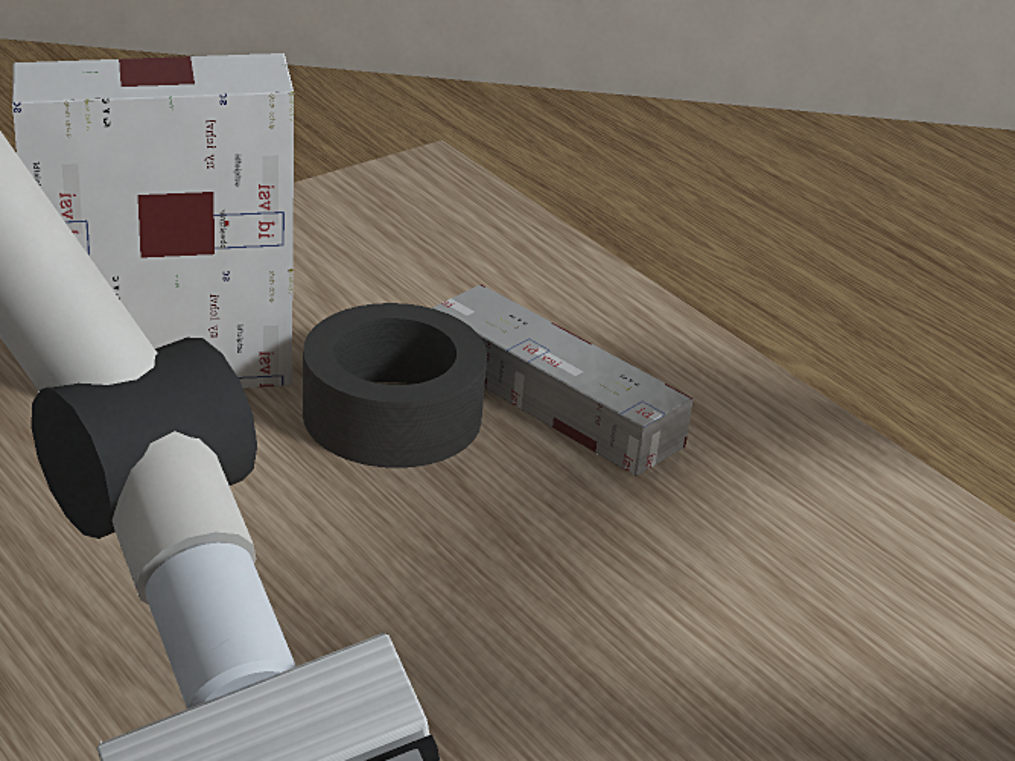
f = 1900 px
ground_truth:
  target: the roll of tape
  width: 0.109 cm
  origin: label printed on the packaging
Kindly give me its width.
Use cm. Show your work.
0.109 cm can't be right, so I'll go by the picture.
Distance ≈ 114.9 cm
Opposite edges: (303, 385), (483, 385)
Apparent size = 483 - 303 = 180 px
Actual size = distance * apparent size / focal length = 114.9 * 180 / 1900 = 10.9 cm
